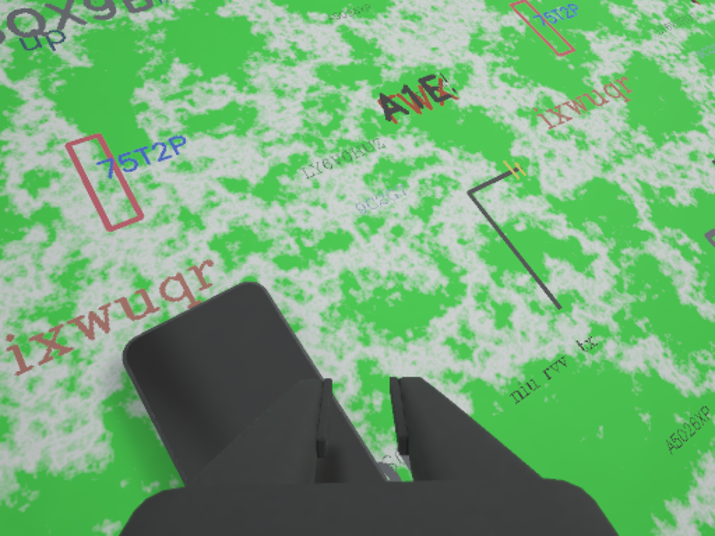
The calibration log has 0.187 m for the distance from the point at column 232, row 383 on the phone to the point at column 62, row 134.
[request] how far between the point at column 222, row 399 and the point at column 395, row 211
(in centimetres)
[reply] 15.3
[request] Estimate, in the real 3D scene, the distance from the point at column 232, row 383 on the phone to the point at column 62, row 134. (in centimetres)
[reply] 18.7
